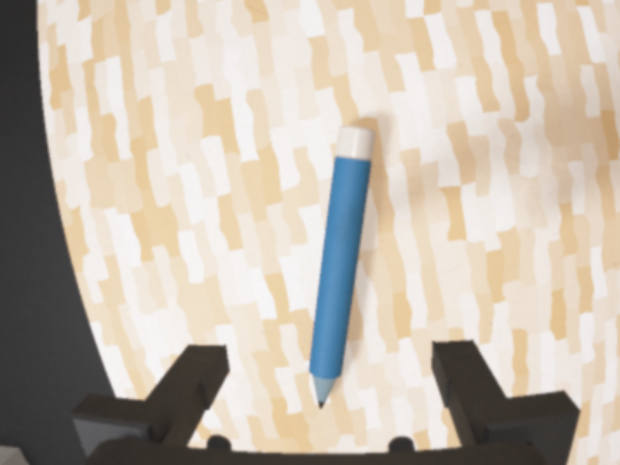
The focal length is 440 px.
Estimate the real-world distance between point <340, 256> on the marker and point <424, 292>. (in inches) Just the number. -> 1.9
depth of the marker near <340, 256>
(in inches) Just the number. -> 7.6
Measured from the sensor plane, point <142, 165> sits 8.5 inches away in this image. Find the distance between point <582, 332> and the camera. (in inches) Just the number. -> 7.9
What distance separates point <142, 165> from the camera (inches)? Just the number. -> 8.5
